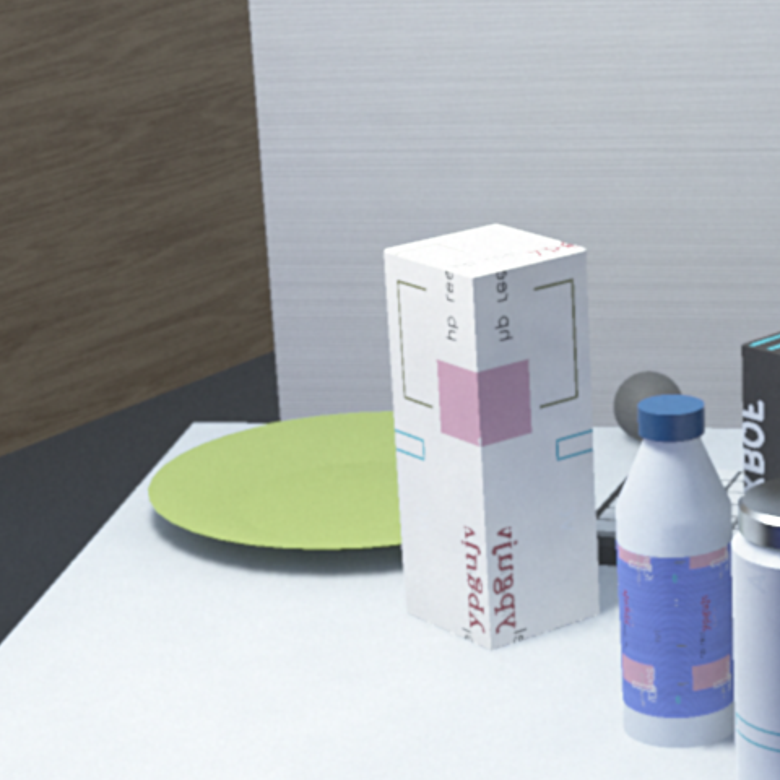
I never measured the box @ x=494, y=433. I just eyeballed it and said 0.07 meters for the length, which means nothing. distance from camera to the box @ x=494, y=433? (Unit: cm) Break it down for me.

Physical span ~ 20.7 cm
Edge pixels: (483, 229), (509, 644)
Span in pixels = sqrt((509 - 483)**2 + (644 - 229)**2) = 416 px
Focal length ~ 2900 px
Distance = focal length * physical span / span in pixels = 2900 * 20.7 / 416 = 144.3 cm
